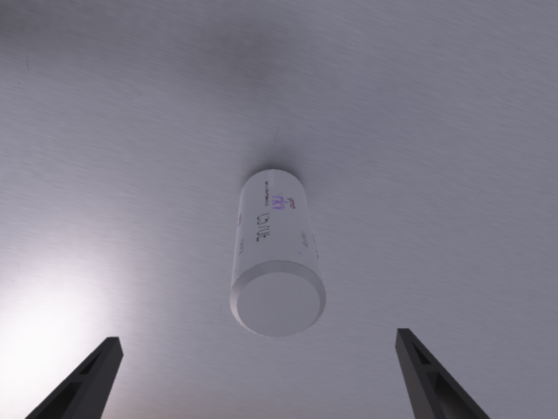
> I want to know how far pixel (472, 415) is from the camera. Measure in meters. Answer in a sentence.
I'd estimate 0.107 m.
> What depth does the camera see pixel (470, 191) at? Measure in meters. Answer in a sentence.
It's about 0.349 m away.
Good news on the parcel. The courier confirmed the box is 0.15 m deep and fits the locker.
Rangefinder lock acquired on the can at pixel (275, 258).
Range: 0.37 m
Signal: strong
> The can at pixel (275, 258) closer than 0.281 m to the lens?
No
